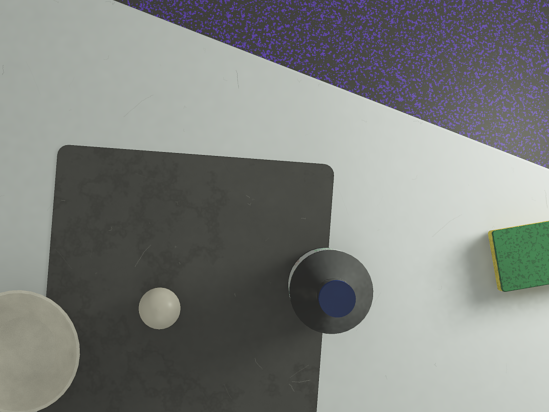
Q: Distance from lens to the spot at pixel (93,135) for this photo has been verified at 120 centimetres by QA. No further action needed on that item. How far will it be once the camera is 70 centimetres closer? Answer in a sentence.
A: Going by the figure you gave, it's 50 centimetres.
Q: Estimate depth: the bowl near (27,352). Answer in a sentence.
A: The camera depth at the bowl near (27,352) is 119.2 centimetres.
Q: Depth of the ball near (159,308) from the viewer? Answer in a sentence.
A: Measured from the camera, the ball near (159,308) is 115.8 centimetres away.
